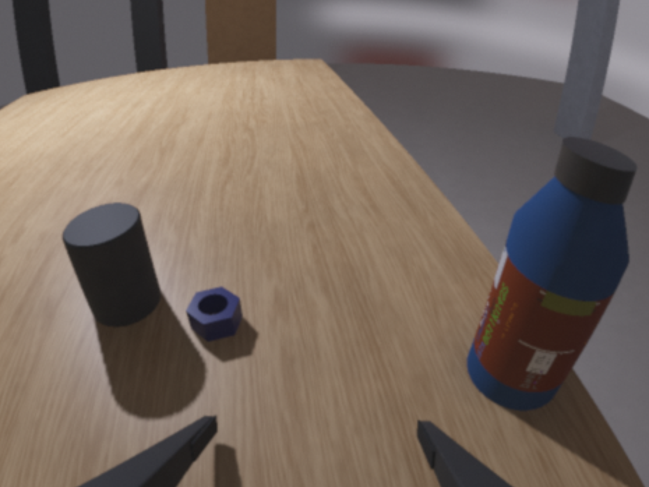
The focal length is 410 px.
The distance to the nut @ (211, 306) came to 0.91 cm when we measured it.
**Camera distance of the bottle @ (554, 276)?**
13 cm.

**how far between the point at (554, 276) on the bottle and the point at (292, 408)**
12.2 cm.

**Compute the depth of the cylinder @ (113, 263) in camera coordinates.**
18.8 cm.

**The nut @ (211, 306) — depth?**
That 0.91 cm doesn't fit this picture. I'd estimate 21.9 cm.

